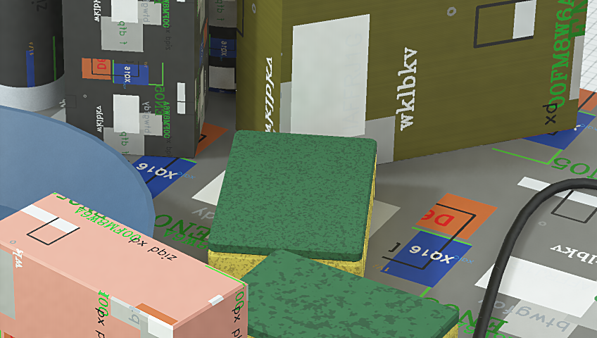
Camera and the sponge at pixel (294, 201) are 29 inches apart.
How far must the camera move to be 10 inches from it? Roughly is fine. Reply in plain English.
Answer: It works out to 19 inches.
